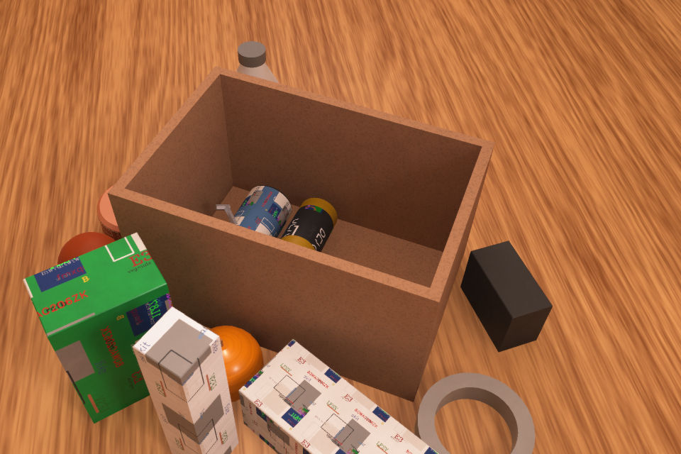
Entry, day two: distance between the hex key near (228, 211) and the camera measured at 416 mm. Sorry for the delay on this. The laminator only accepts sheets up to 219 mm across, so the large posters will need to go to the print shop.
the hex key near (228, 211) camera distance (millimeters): 416
